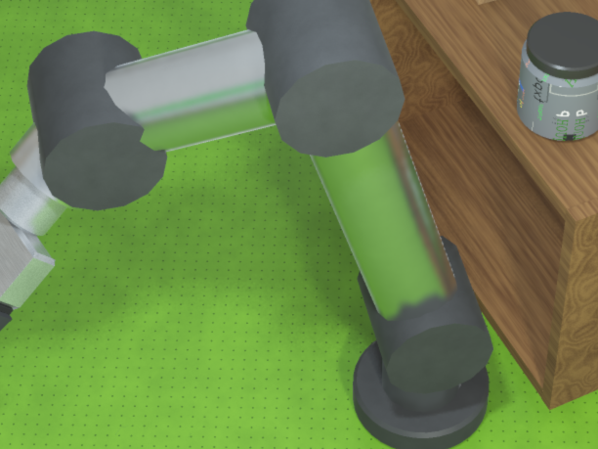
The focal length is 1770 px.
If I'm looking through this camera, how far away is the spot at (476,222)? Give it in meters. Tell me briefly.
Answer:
Close to 2 m.
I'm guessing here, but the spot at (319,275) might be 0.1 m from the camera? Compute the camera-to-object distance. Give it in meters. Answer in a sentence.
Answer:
I'd estimate 1.98 m.
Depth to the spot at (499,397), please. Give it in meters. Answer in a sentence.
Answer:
It's 1.86 m away.
